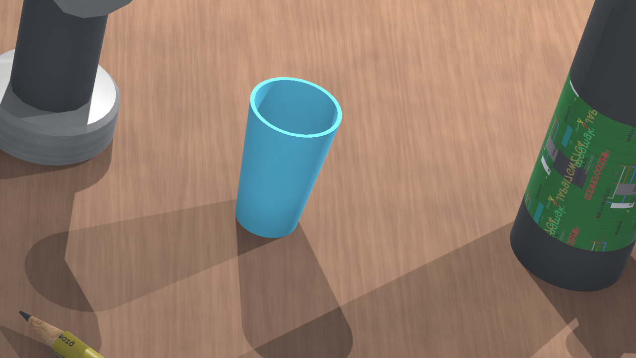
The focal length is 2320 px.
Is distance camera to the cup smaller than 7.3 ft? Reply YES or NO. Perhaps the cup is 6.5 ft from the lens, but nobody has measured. YES
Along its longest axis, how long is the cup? around 0.4 ft
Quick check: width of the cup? around 0.2 ft
